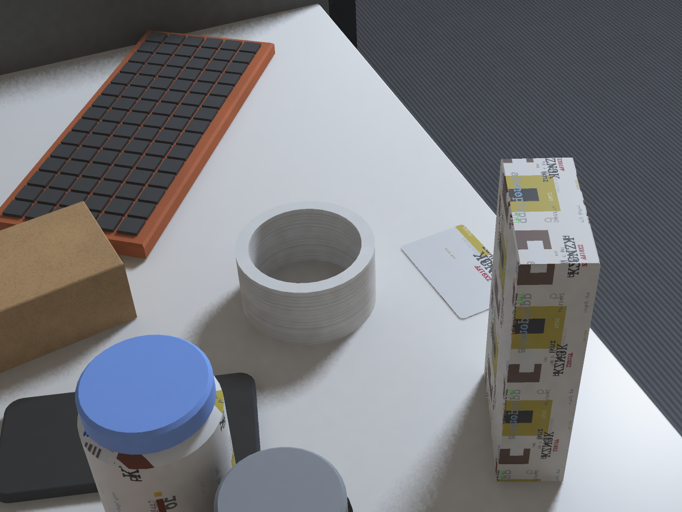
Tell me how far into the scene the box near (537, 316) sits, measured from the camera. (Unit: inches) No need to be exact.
19 inches
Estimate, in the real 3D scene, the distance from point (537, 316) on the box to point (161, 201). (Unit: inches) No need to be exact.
15 inches
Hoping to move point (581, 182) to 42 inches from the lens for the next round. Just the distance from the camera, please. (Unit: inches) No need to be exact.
83 inches
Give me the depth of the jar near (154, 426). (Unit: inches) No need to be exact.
17 inches
